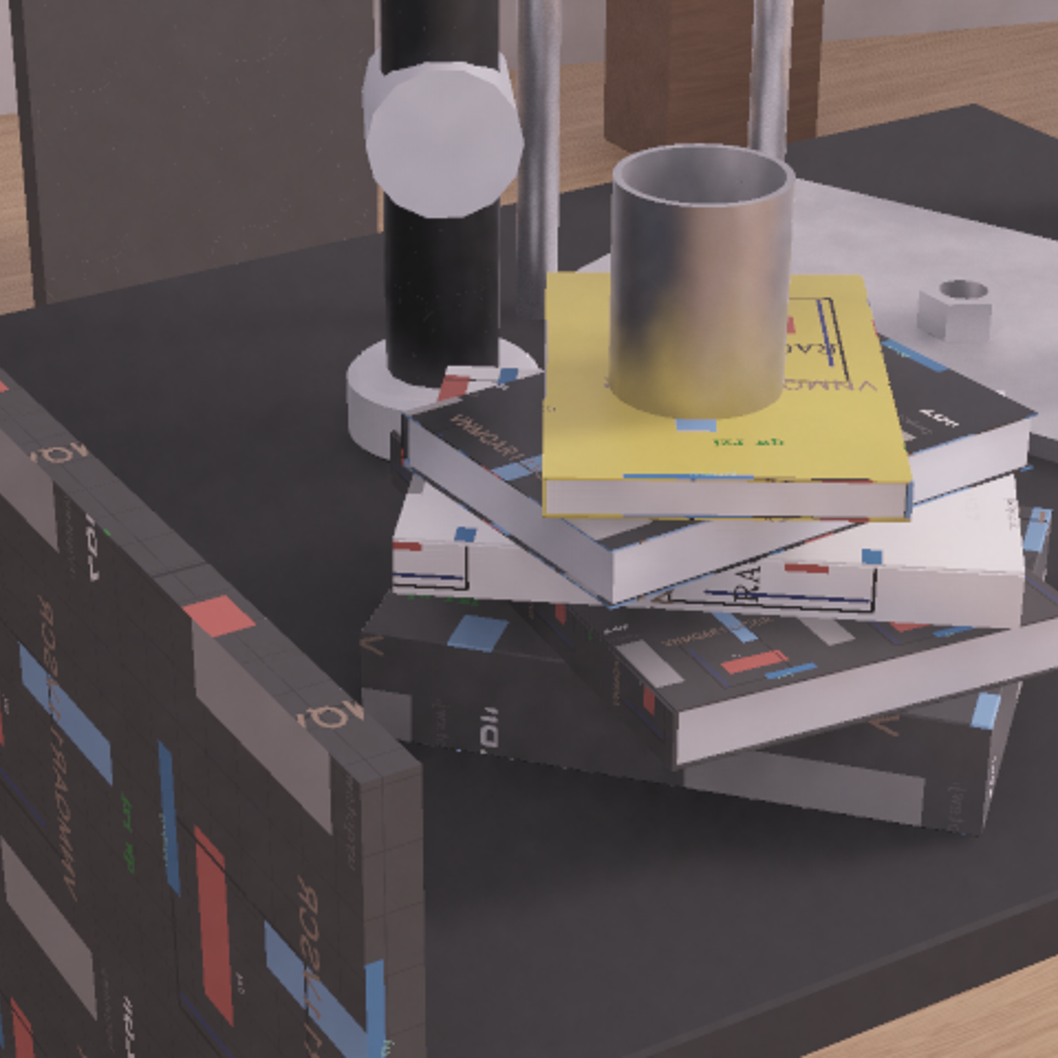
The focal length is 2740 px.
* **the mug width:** 6.4 cm.
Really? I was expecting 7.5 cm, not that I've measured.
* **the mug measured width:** 6.4 cm.
